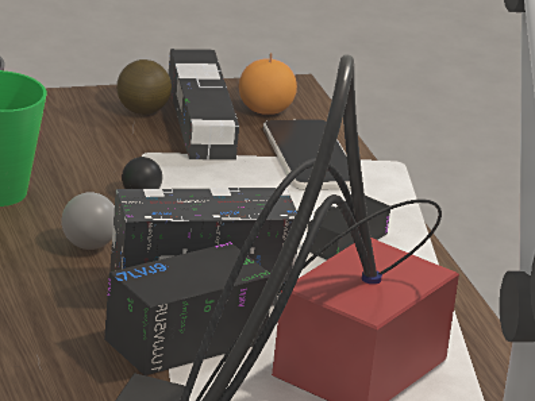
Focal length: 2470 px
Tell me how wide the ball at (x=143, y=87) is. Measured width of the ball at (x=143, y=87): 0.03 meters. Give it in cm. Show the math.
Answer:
Real size ≈ 3.0 cm, as given
There's nothing to calculate: the width is 3.0 cm.
